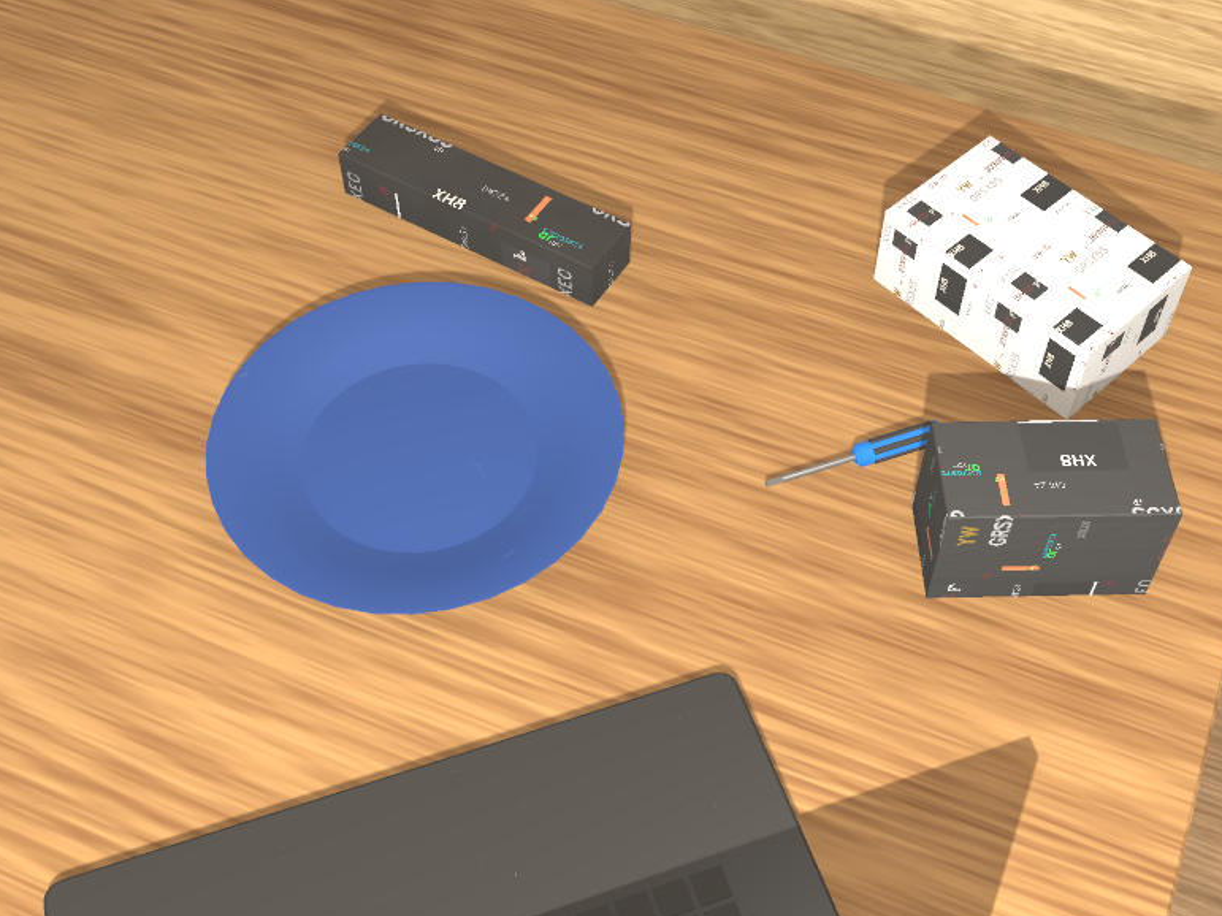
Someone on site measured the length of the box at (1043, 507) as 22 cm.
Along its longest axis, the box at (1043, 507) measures 22 cm.
